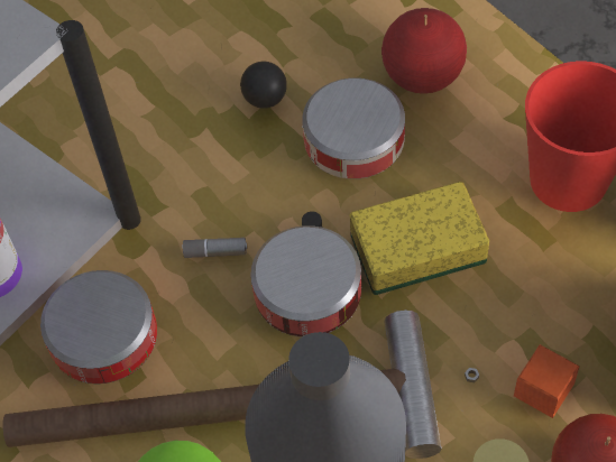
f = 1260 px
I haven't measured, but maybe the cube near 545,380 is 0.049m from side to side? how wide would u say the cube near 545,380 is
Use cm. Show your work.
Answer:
Depth: about 91.2 cm
Endpoints: (524, 368), (568, 393)
Size in pixels = sqrt((568 - 524)^2 + (393 - 368)^2) = 51 px
Actual size = depth * size in pixels / focal length = 91.2 * 51 / 1260 = 3.7 cm
